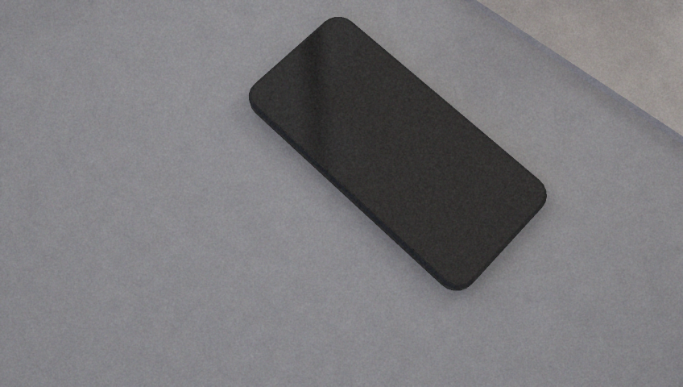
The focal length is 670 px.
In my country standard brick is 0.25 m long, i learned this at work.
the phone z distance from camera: 0.348 m
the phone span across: 0.075 m
